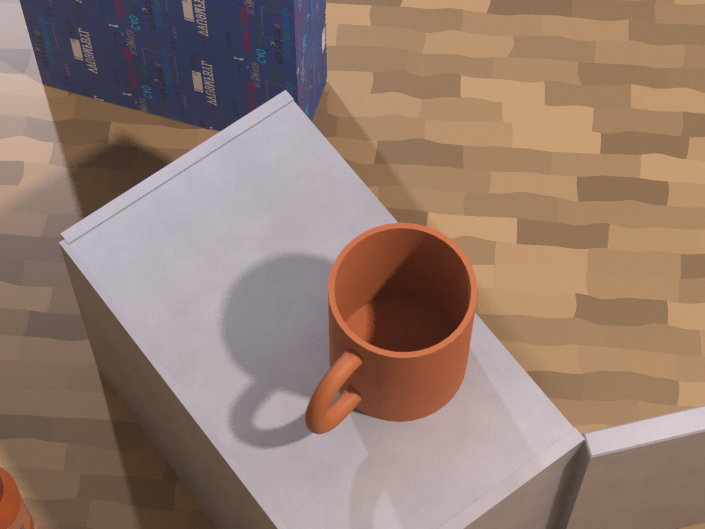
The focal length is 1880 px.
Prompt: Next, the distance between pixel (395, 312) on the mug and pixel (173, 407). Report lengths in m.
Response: About 0.131 m

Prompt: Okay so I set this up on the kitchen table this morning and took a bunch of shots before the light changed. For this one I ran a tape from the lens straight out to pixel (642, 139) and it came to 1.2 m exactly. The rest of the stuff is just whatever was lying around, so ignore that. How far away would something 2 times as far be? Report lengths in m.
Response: 2.4 m

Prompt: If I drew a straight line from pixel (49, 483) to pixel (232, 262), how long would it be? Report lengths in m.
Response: About 0.213 m

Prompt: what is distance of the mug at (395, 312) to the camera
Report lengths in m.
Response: About 0.957 m

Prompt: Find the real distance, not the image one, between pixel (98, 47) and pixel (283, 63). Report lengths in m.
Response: About 0.126 m

